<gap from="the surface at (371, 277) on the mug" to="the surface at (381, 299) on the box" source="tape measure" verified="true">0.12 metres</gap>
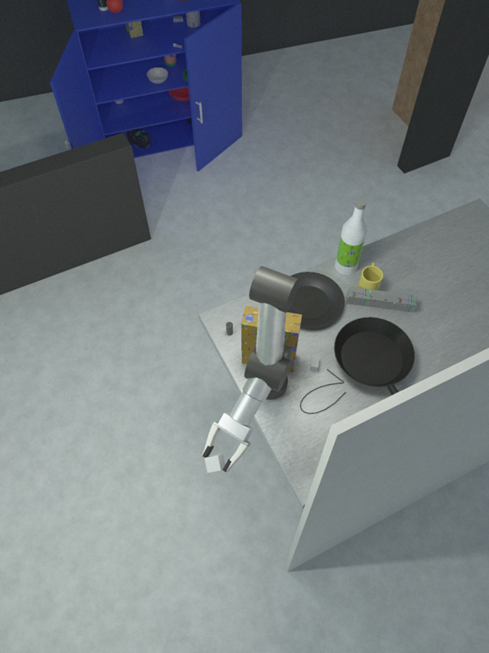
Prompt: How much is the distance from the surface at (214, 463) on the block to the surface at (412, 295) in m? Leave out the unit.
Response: 1

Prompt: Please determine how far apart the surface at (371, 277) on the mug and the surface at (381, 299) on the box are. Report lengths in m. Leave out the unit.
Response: 0.12

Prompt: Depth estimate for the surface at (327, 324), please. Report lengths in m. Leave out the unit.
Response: 2.04

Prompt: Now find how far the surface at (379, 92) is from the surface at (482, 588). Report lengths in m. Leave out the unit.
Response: 3.37

